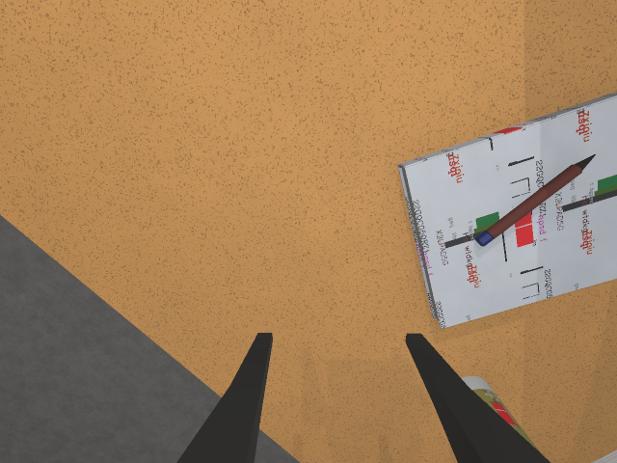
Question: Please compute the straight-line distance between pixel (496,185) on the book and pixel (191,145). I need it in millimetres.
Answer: 221

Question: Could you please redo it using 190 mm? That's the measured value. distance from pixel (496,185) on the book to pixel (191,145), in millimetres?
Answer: 190

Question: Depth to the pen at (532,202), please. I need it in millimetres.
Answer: 176

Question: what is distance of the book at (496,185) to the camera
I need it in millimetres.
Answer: 179

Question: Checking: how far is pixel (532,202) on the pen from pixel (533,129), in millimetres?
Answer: 42

